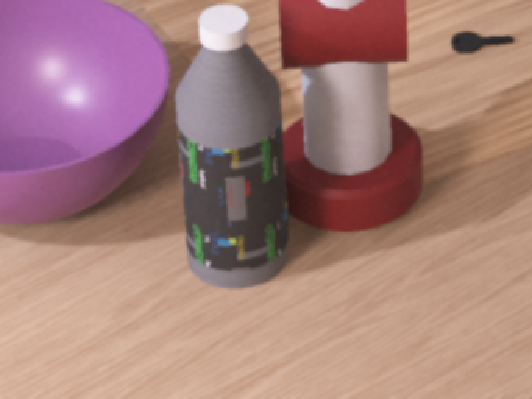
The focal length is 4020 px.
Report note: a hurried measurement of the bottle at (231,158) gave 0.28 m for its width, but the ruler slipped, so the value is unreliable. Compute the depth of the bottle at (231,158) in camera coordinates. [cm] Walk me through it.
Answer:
Actual size ~ 6.4 cm
Edges: (180, 149), (283, 143)
Size in the image = sqrt((283 - 180)**2 + (149 - 143)**2) = 103 px
Depth = focal length * actual size / size in the image = 4020 * 6.4 / 103 = 249.8 cm
